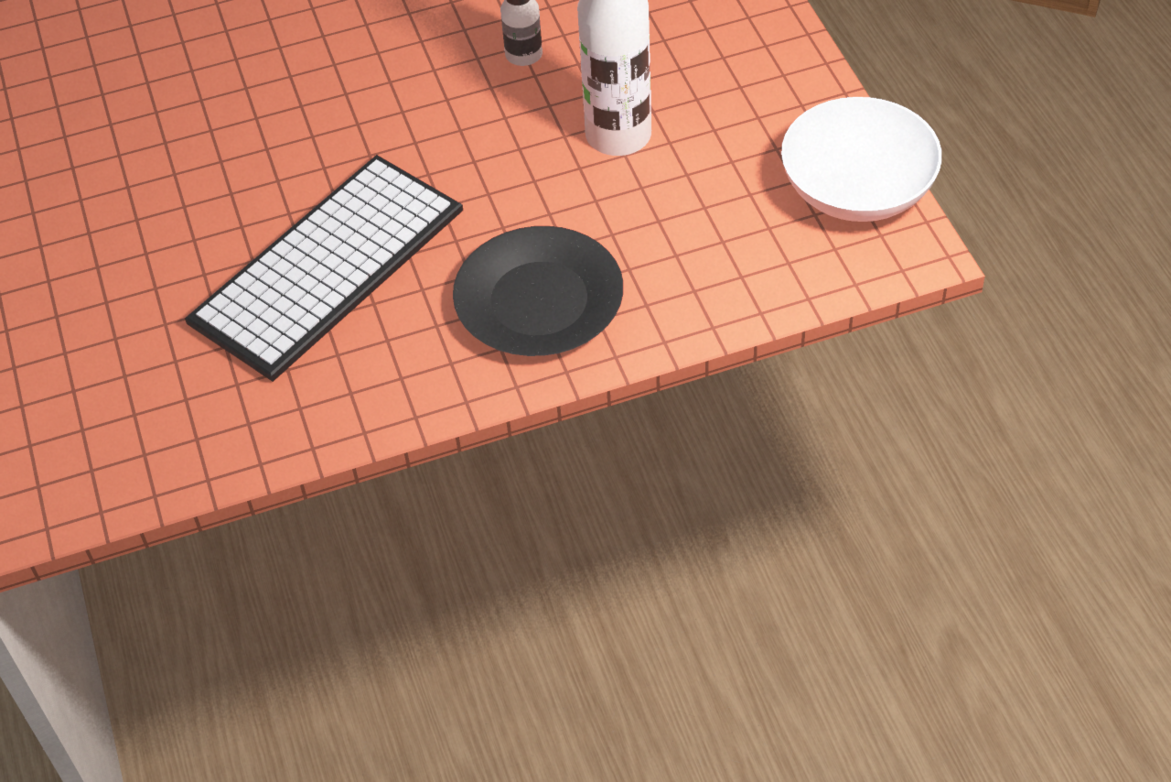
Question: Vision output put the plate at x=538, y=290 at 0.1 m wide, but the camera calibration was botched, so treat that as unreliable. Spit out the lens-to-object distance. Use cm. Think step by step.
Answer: Actual size ≈ 18.1 cm
Edge pixels: (453, 290), (623, 290)
Size in the image = 623 - 453 = 170 px
Focal length ≈ 1880 px
Depth = focal length × actual size / size in the image = 1880 × 18.1 / 170 = 200.2 cm
